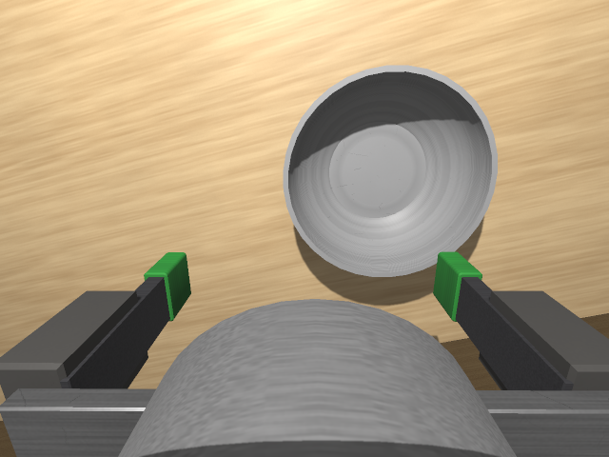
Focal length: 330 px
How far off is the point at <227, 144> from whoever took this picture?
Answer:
22.2 cm.
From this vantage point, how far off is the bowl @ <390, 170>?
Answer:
21.9 cm.
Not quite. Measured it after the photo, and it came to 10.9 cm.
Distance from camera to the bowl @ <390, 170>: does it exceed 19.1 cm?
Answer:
No.
